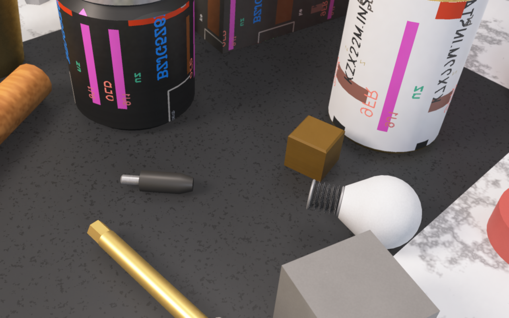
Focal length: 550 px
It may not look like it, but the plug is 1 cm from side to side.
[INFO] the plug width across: 1 cm.
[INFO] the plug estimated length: 4 cm.
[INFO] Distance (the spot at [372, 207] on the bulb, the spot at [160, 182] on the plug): 10 cm.
